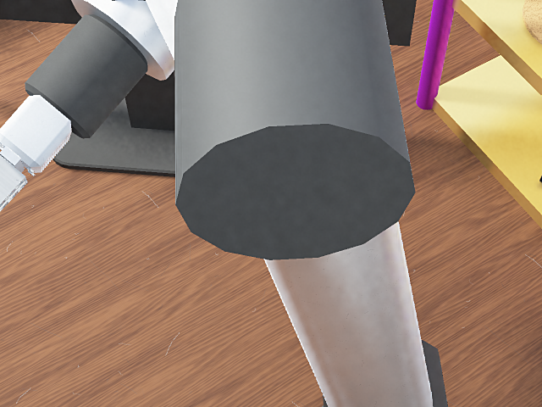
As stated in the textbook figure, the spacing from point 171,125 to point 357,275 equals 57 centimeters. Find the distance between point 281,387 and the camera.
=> about 87.7 centimeters
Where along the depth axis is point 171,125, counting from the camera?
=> about 102.5 centimeters
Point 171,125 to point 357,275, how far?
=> 57 centimeters
